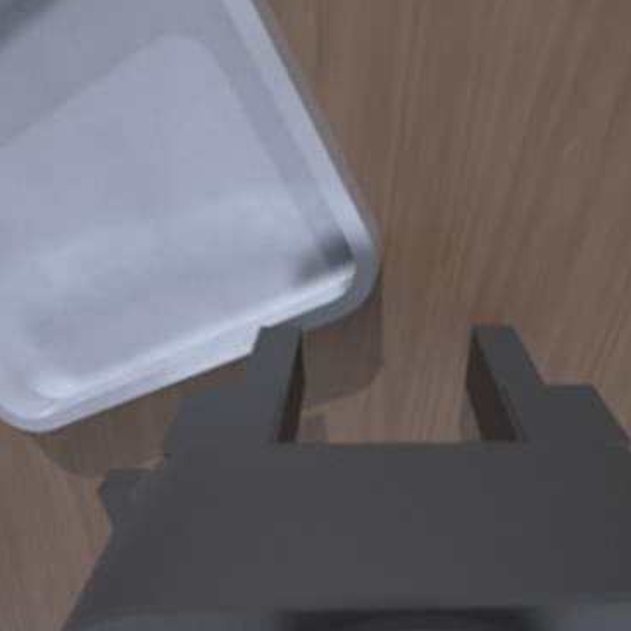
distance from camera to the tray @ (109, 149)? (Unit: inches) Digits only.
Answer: 5.3
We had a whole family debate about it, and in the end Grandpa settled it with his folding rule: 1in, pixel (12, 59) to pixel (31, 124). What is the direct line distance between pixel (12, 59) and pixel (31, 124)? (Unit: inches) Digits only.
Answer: 1
